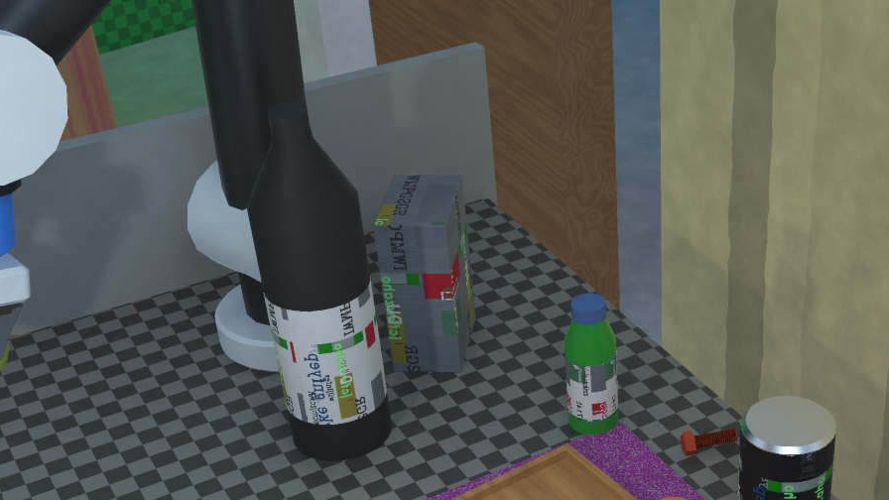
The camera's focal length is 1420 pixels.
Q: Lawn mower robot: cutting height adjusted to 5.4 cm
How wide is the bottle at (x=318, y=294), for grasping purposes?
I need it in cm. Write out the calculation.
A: Depth ≈ 115.6 cm
Edges: (263, 291), (368, 270)
Span in the image = √((368 - 263)² + (291 - 270)²) = 107 px
Physical span = depth · span in the image / focal length = 115.6 · 107 / 1420 = 8.7 cm
